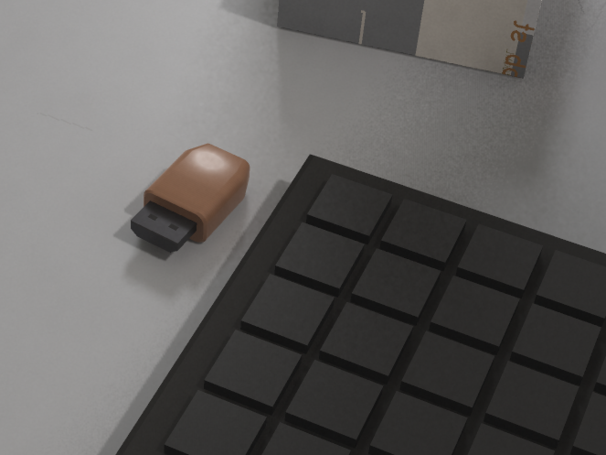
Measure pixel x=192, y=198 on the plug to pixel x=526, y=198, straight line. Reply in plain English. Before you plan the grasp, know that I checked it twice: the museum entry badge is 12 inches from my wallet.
It's about 4 inches.
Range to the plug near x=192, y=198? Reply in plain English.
That's 14 inches.
